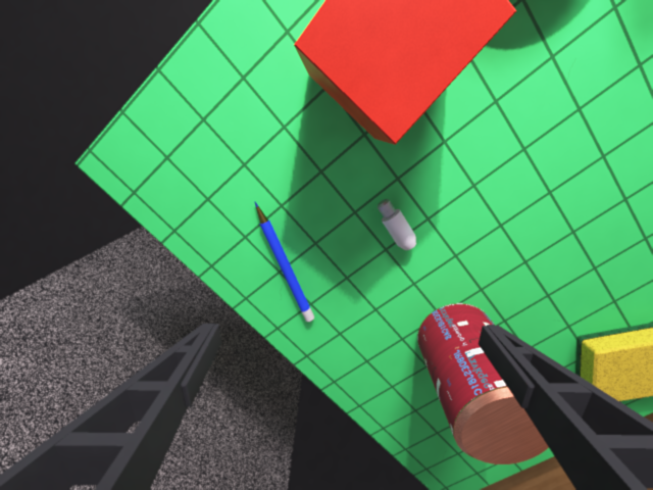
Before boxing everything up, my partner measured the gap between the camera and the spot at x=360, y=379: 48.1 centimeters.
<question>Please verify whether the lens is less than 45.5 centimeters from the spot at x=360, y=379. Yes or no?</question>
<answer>no</answer>
